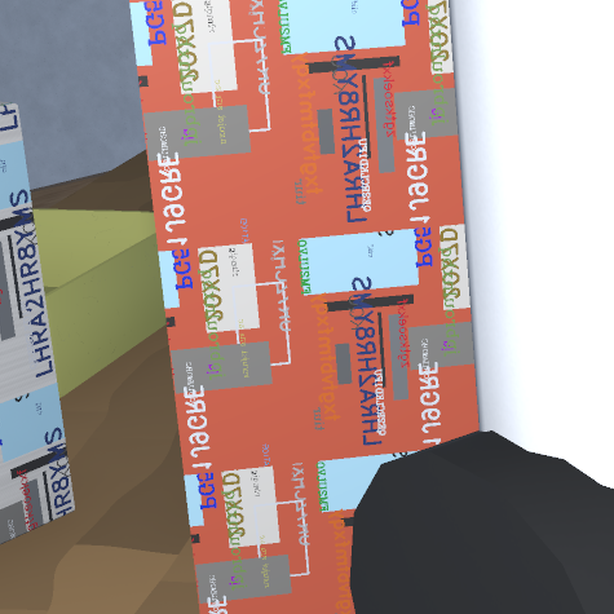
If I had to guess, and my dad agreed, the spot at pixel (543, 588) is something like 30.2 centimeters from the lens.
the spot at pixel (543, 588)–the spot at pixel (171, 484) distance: 40.7 centimeters
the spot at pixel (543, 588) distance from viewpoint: 18.1 centimeters
